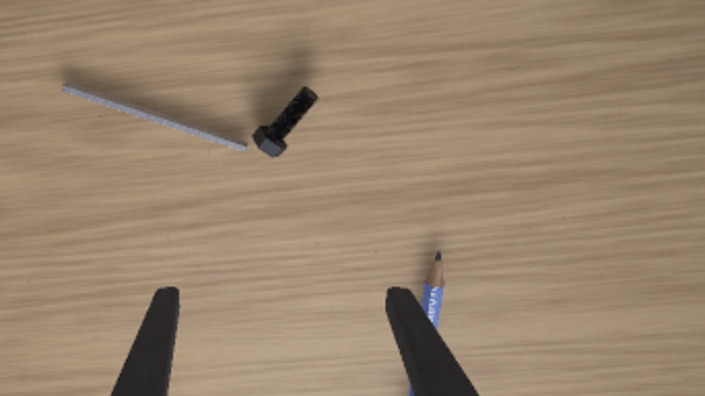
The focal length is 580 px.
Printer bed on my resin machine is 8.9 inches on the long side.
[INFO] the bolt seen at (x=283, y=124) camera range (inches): 8.7
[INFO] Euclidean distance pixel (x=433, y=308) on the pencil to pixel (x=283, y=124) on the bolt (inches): 4.4
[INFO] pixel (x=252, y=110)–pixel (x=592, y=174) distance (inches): 5.5
